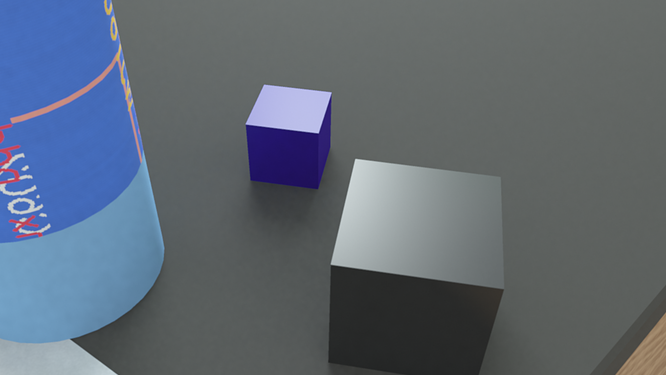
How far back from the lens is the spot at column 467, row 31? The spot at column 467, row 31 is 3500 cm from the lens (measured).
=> Roughly 32.4 cm. The 3500 cm figure must have the wrong number or unit.
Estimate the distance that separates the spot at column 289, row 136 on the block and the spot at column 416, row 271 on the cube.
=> 8.4 cm
